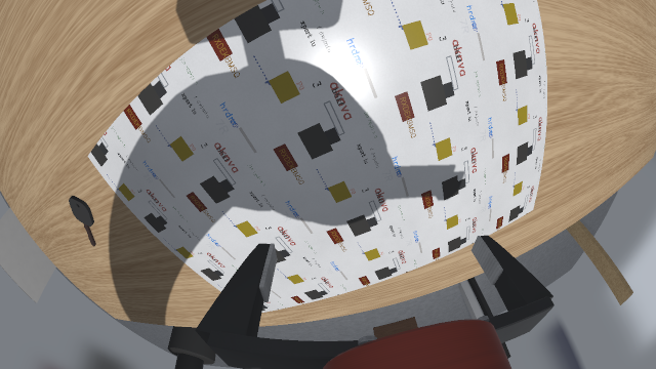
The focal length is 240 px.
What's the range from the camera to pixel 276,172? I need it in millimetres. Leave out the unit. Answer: 122
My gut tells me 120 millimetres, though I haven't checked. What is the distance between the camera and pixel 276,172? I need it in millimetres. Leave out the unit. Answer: 122
